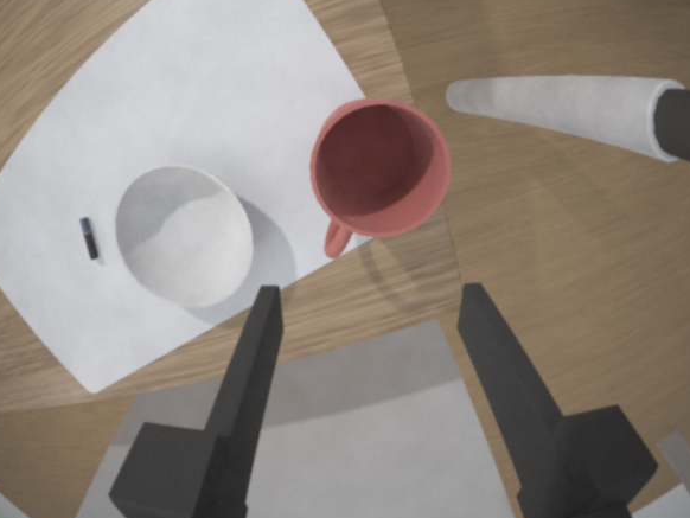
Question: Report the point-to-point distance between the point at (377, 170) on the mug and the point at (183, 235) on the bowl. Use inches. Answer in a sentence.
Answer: It's about 7.3 inches.

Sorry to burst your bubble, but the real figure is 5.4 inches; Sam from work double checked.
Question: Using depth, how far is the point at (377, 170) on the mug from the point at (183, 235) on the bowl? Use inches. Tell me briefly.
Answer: Using the given value, 5.4 inches.

